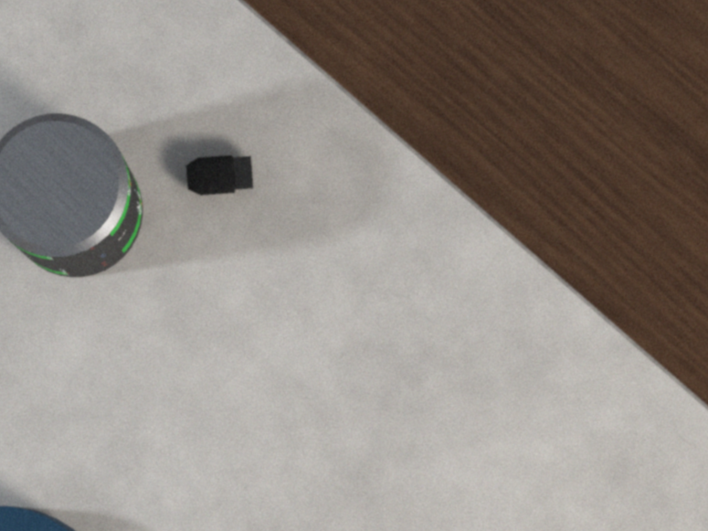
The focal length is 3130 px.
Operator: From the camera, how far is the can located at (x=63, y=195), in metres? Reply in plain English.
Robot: Looks like 1.42 metres.
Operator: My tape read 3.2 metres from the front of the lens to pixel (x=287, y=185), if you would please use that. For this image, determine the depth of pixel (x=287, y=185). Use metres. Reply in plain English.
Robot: From what you told me, 3.2 metres.
